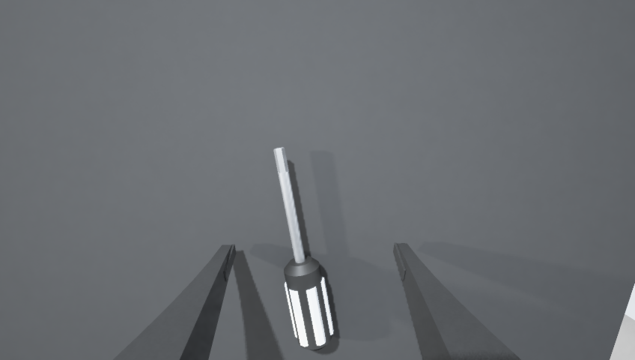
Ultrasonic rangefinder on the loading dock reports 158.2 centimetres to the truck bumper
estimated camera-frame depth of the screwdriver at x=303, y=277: 13.6 centimetres
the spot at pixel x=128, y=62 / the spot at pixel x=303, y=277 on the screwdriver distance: 11.5 centimetres
